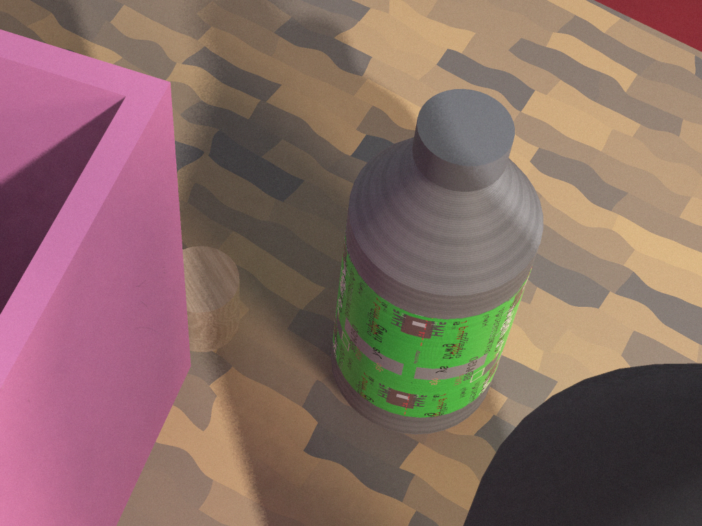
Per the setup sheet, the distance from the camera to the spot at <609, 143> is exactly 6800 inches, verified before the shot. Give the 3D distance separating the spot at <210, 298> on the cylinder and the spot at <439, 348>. 3.8 inches
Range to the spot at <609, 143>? About 23 inches, going by the photo. Is 6800 inches a typo?
